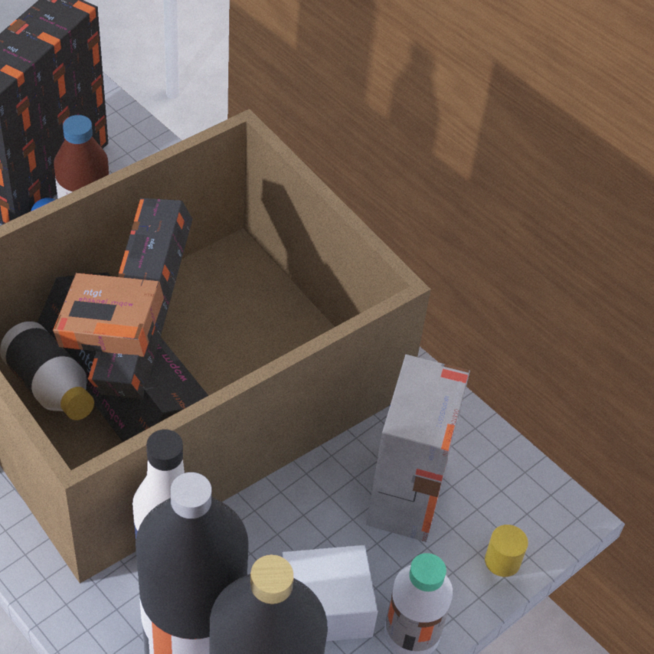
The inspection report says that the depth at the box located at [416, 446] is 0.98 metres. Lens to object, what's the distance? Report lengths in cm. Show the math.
Distance ≈ 98.0 cm (given)
Answer: 98.0 cm
